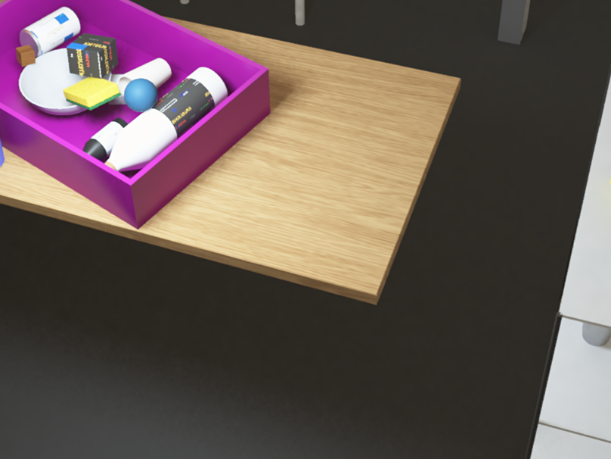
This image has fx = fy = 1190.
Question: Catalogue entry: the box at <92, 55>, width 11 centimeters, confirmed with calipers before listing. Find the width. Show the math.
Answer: Actual size = 11.0 cm (from the question)
So the width is 11.0 cm.
